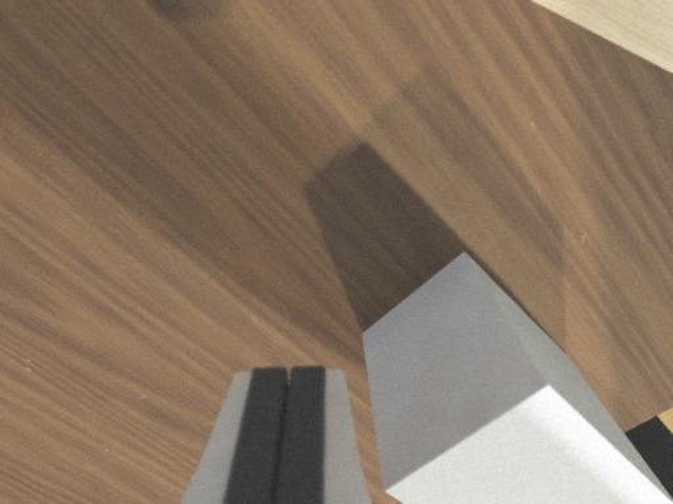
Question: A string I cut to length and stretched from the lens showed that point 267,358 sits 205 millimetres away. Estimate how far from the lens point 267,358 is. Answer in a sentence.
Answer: Point 267,358 sits 205 millimetres from the camera.

